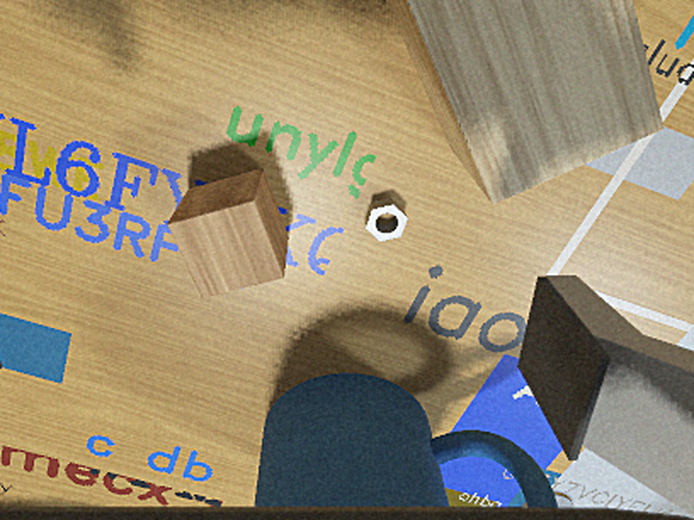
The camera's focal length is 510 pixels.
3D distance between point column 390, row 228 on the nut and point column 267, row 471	4.1 inches
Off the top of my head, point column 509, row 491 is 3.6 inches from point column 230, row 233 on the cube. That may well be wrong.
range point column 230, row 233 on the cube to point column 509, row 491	7.9 inches
